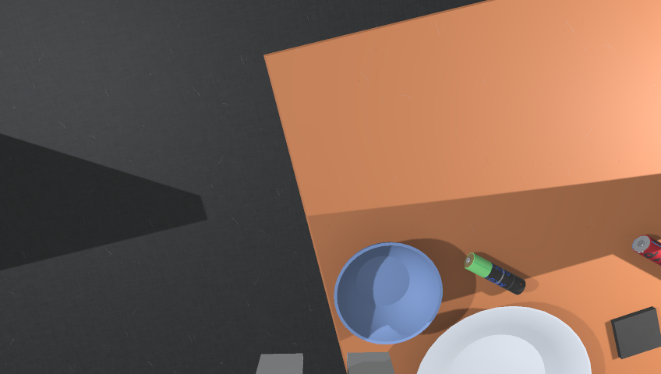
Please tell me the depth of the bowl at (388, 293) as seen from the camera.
about 18 inches
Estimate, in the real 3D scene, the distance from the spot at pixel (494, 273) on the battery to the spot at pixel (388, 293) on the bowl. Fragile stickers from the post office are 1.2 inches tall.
about 4 inches
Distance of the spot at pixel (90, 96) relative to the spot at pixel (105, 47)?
about 5 inches
